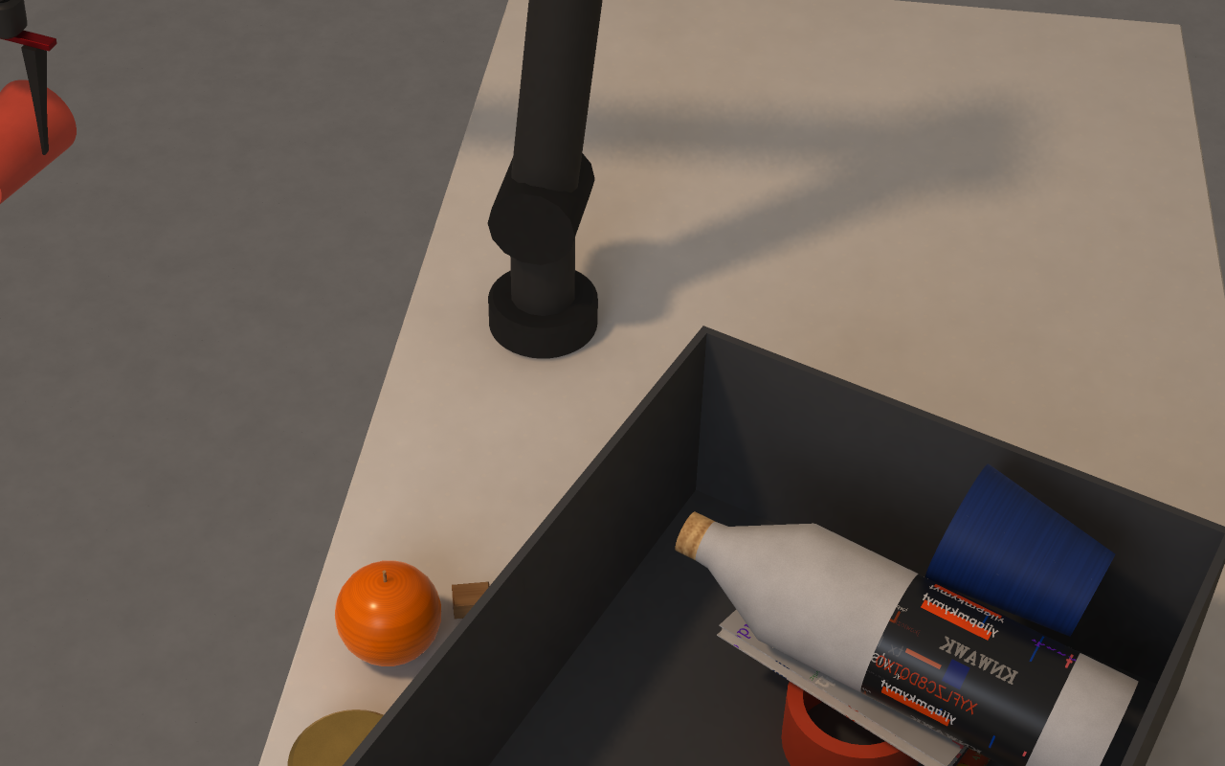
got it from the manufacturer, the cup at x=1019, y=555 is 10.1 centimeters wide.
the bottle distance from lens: 119.9 centimeters.
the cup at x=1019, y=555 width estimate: 10.1 centimeters.
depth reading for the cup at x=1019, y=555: 121.1 centimeters.
